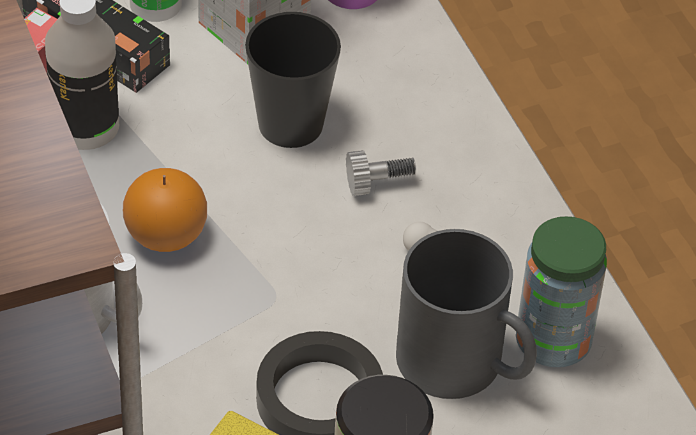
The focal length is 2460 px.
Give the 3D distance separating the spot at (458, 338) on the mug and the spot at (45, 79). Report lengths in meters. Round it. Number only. 0.5
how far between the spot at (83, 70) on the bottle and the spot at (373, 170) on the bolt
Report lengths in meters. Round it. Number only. 0.3
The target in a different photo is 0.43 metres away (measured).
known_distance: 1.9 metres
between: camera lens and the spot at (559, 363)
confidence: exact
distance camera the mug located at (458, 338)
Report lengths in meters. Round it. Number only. 1.8
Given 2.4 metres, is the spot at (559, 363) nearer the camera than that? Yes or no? yes
